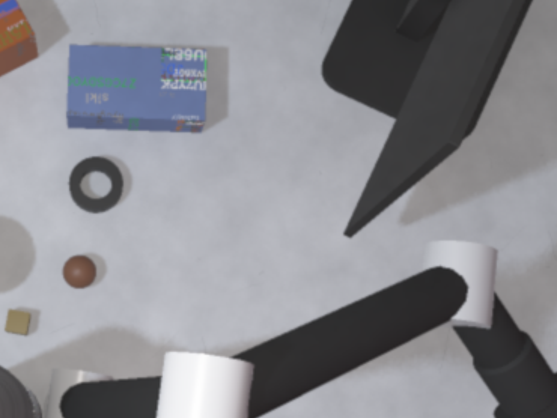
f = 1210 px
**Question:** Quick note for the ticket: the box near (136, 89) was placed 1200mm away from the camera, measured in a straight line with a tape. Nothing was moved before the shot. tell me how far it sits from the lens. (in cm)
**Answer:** 120

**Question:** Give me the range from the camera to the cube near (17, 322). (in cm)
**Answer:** 119.2

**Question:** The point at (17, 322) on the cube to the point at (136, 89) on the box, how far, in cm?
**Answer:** 25.9

